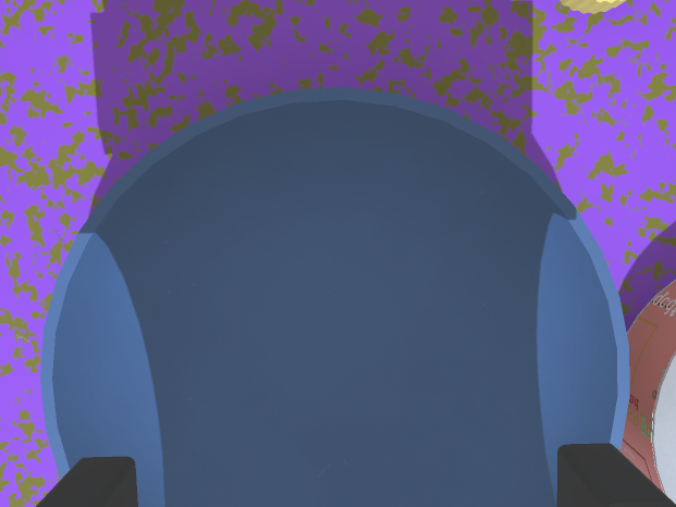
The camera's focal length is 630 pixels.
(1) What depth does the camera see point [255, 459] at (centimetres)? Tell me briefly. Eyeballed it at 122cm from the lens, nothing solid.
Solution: Estimated at 19.3 centimetres.
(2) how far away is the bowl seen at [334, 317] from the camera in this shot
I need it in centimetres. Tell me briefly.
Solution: About 18.9 centimetres from the camera.
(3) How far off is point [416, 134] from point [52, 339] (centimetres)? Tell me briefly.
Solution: roughly 10.3 centimetres
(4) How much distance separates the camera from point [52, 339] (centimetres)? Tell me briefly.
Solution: 15.6 centimetres, roughly.
